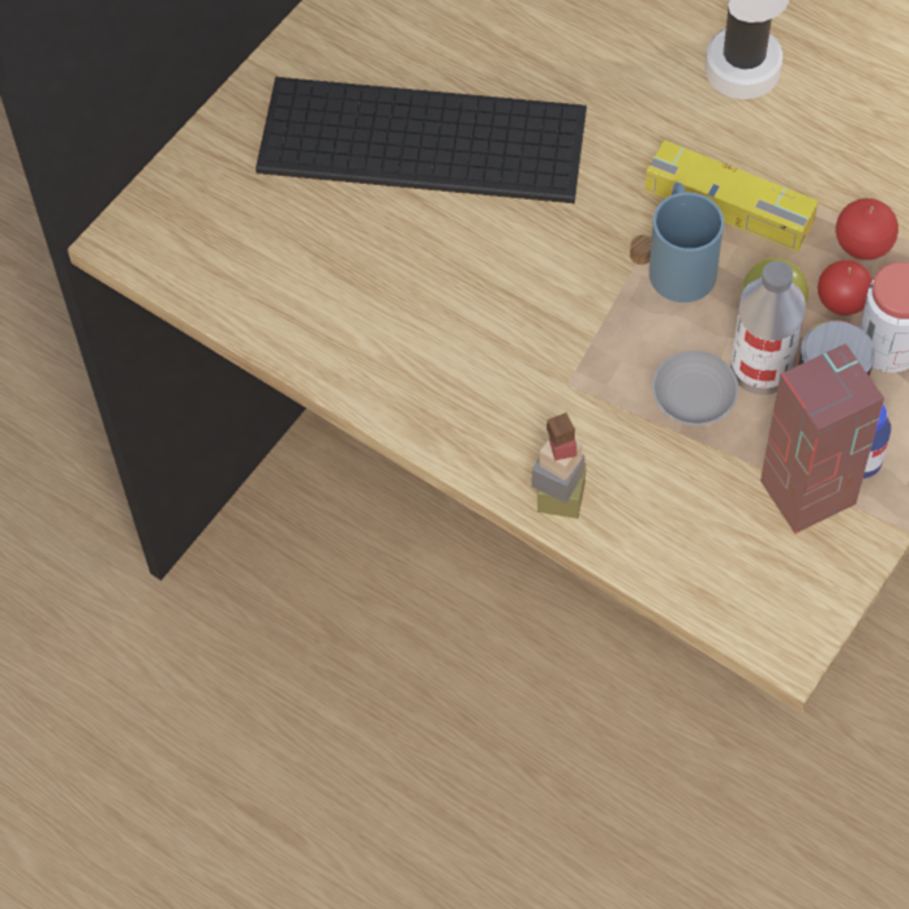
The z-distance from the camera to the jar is 2.36 m.
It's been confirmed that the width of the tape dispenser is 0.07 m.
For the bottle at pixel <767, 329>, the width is 0.06 m.
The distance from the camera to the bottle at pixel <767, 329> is 2.33 m.
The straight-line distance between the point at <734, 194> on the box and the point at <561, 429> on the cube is 0.42 m.
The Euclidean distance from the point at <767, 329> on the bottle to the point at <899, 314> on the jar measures 0.14 m.
